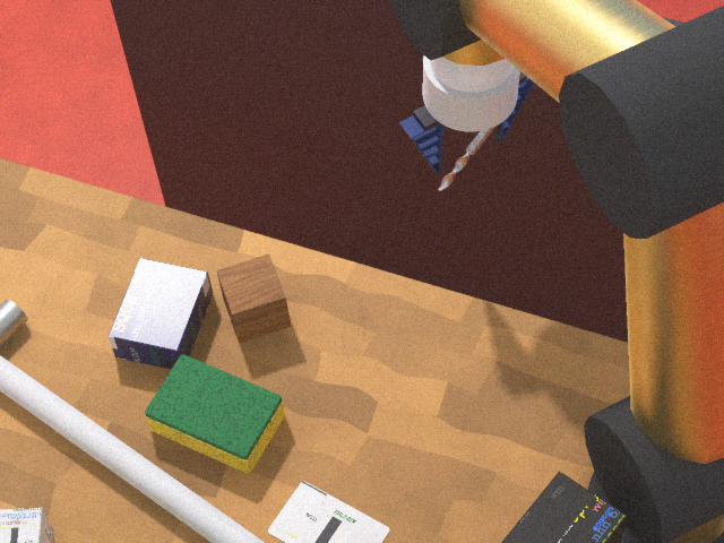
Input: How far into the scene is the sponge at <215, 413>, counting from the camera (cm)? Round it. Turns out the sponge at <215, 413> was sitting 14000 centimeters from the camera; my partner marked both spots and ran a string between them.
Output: I think there's been a mix-up: it looks like 141 centimeters, not 14000 centimeters.
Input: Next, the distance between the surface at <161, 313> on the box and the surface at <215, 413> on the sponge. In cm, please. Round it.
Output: around 11 centimeters
